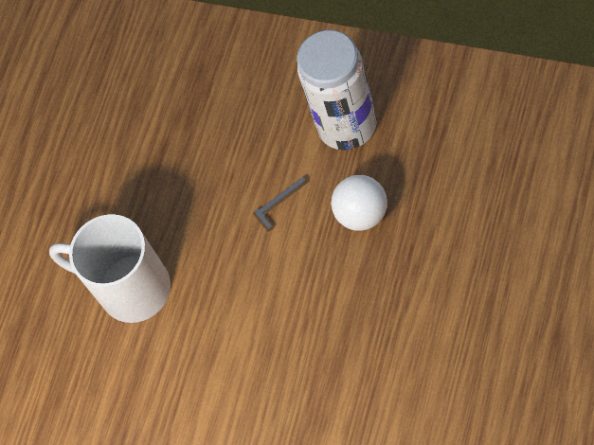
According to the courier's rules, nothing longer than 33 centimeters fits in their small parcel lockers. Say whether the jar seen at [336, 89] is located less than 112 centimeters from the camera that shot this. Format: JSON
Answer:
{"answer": false}
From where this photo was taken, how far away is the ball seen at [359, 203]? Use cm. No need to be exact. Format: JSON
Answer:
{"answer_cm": 148}
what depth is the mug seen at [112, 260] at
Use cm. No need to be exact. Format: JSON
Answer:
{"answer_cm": 155}
